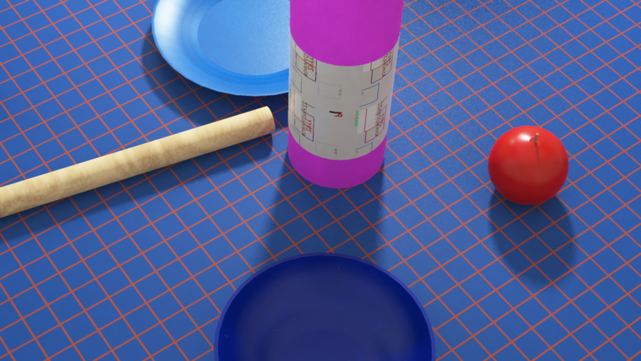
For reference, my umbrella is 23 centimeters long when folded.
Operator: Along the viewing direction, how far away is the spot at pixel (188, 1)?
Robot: Approximately 107.7 centimeters.
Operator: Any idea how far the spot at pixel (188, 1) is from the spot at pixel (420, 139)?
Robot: Approximately 27.8 centimeters.
